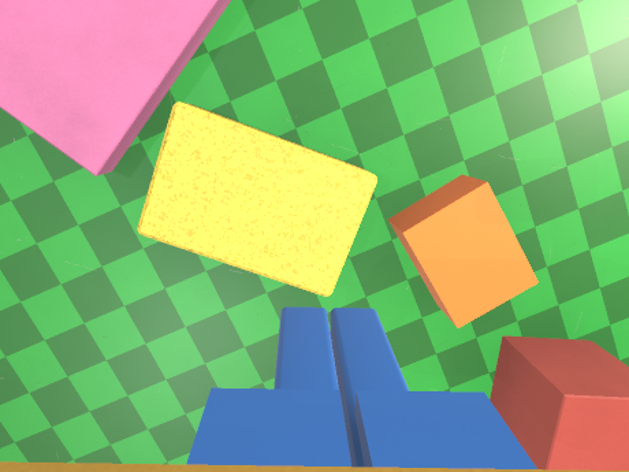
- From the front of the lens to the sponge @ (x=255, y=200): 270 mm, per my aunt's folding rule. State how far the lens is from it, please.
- 270 mm.
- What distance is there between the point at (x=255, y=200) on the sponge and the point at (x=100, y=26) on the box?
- 118 mm.
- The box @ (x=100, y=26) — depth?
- 251 mm.
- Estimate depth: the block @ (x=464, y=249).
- 284 mm.
